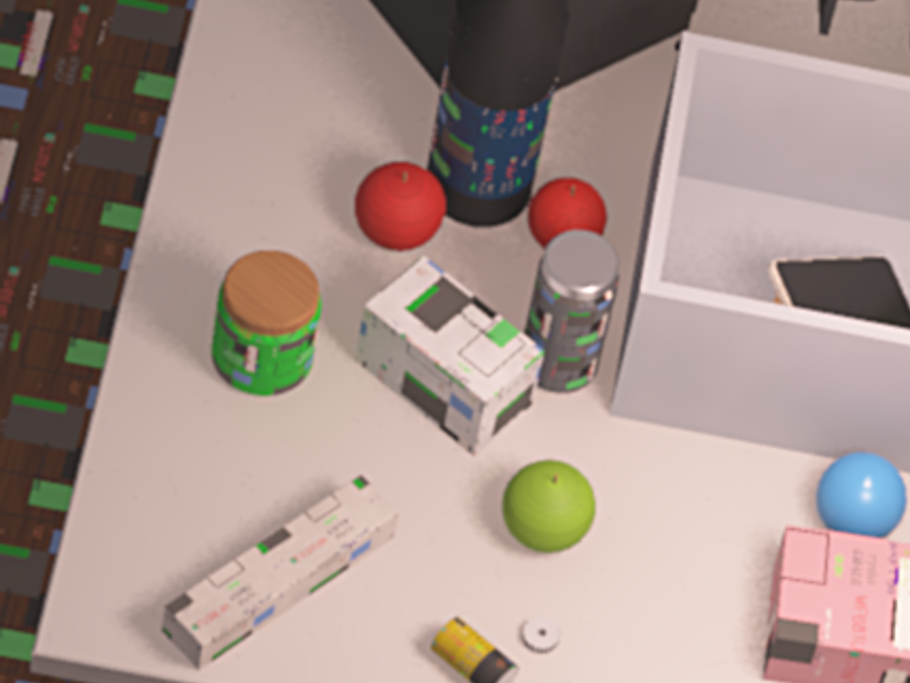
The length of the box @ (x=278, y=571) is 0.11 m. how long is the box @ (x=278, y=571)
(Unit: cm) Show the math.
Real size ≈ 11.0 cm (given)
There's nothing to calculate: the length is 11.0 cm.
